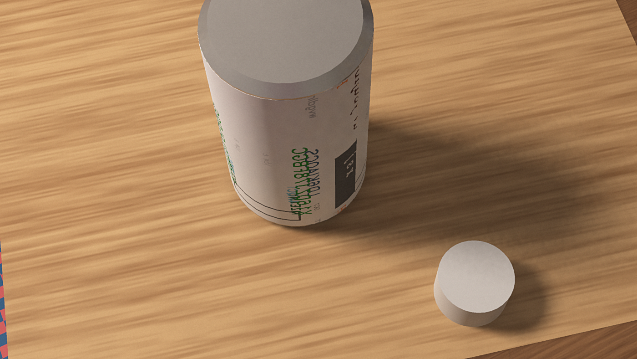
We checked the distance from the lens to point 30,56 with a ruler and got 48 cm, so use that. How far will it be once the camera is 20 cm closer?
It works out to 28 cm.
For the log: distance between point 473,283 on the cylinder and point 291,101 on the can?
It comes to 12.8 cm.
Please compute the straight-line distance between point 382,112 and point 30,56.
18.9 cm
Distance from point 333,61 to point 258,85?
It comes to 2.9 cm.
